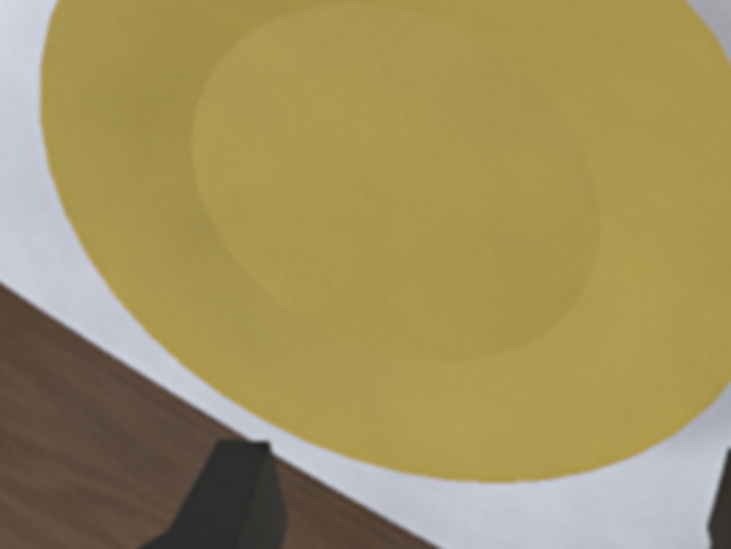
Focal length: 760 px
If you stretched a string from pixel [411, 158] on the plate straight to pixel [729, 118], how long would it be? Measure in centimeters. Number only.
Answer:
9.9
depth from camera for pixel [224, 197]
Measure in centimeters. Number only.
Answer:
27.8
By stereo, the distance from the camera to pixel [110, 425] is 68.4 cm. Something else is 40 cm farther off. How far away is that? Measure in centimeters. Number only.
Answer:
108.4
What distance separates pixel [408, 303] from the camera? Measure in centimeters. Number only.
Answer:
27.5
